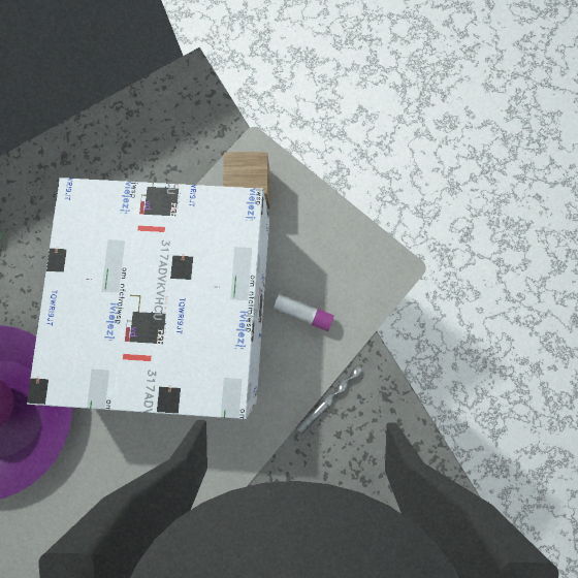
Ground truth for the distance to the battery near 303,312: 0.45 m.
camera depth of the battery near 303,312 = 0.45 m
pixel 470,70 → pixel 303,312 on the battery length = 1.52 m
